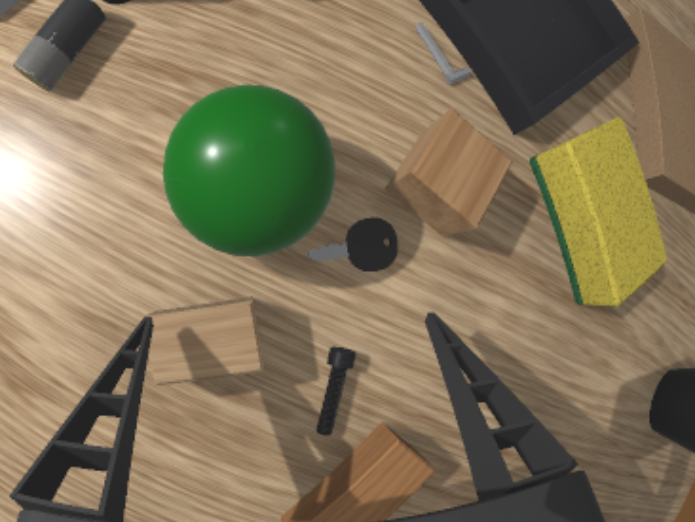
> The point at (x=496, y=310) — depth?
roughly 21.6 cm
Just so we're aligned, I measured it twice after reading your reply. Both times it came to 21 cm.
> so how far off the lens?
21 cm
